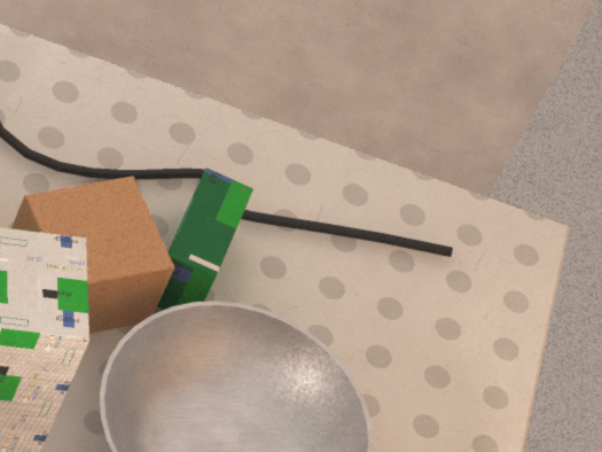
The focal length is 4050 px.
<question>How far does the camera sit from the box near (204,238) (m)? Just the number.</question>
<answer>2.49</answer>
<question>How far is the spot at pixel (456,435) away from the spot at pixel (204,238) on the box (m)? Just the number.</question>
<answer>0.2</answer>
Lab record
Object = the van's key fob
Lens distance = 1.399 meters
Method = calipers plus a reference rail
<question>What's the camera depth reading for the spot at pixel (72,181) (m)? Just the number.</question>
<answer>2.55</answer>
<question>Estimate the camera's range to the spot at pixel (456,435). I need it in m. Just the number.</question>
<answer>2.52</answer>
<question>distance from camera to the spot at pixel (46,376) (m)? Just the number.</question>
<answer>2.27</answer>
